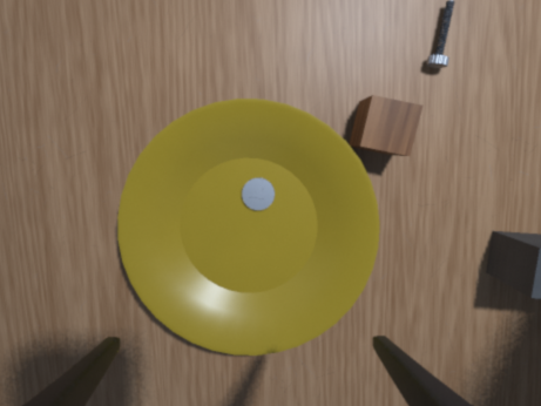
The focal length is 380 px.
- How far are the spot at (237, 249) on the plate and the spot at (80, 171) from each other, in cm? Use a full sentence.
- The vector from the spot at (237, 249) on the plate to the spot at (80, 171) has a length of 11.6 cm.
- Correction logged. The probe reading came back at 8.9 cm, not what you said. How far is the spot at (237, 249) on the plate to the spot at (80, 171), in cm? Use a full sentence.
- The straight-line distance between the spot at (237, 249) on the plate and the spot at (80, 171) is 8.9 cm.
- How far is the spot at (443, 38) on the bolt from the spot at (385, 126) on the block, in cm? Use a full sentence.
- The direct distance between the spot at (443, 38) on the bolt and the spot at (385, 126) on the block works out to 5.3 cm.
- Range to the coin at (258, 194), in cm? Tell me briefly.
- The depth at the coin at (258, 194) is 18.9 cm.
